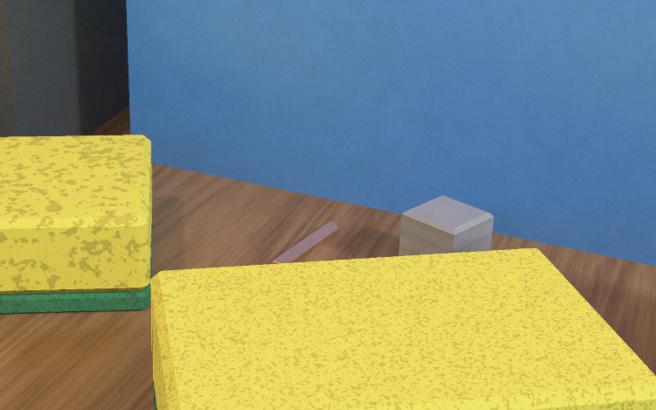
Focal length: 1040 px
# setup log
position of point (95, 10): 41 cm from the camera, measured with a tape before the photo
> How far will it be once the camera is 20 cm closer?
21 cm.
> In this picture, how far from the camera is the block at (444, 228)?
30.9 cm.
